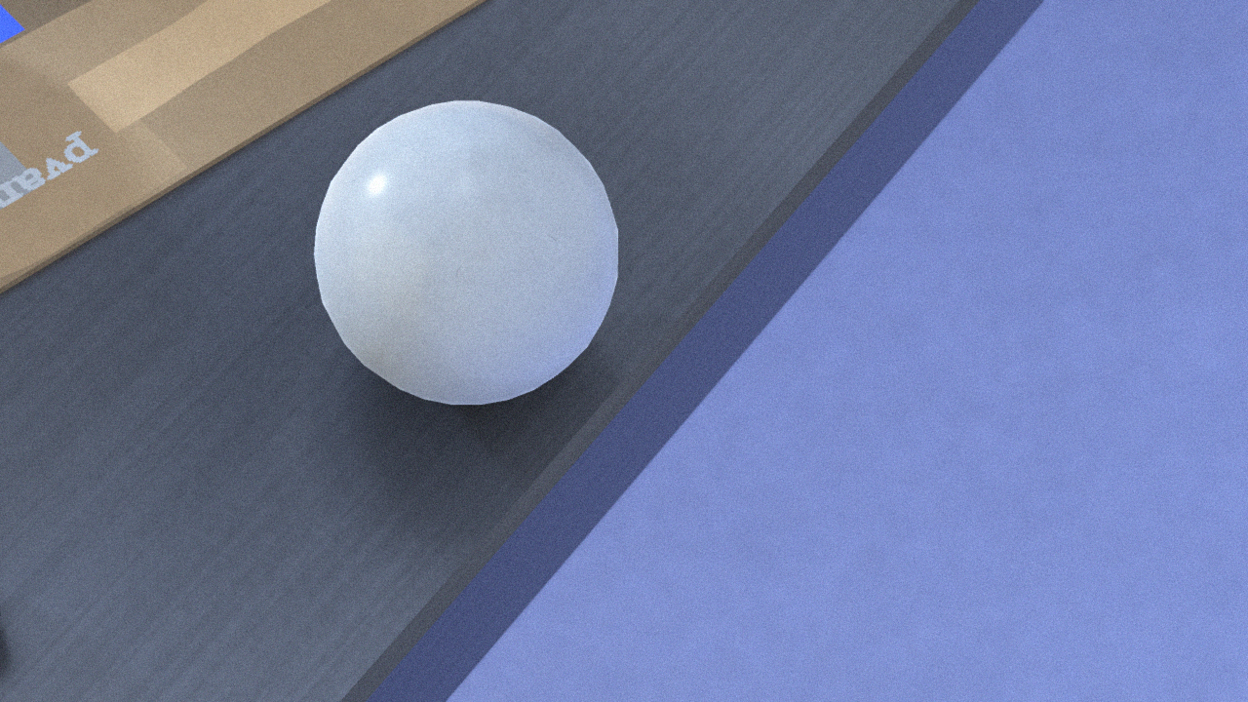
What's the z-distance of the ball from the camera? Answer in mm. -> about 325 mm
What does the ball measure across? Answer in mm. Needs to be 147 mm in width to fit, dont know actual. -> about 42 mm
